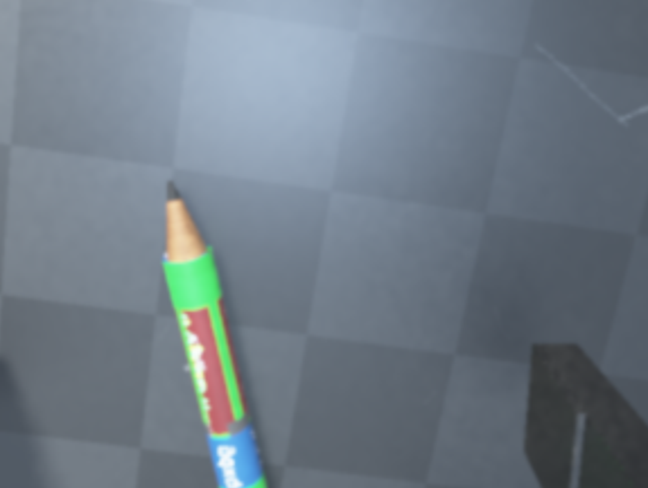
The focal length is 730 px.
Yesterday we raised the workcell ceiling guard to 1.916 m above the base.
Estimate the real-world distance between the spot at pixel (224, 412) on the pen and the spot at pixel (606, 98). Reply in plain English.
roughly 0.097 m

